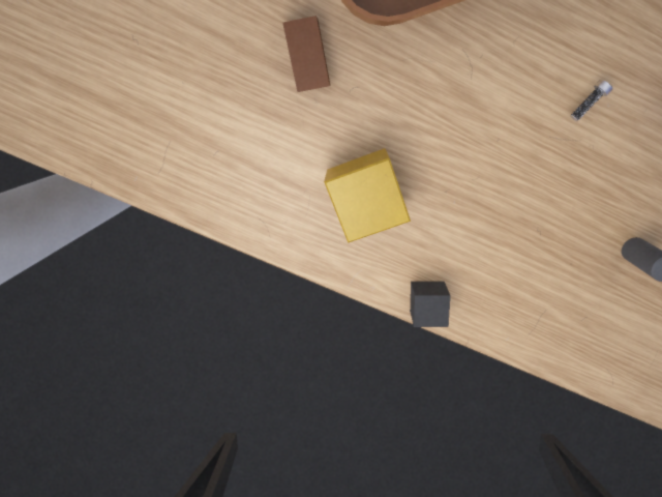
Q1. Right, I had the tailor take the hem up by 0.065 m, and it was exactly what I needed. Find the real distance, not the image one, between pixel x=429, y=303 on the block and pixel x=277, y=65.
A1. Roughly 0.223 m

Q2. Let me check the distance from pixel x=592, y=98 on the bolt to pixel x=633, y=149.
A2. Roughly 0.06 m

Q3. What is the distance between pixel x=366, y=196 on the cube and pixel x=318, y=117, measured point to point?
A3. Roughly 0.08 m

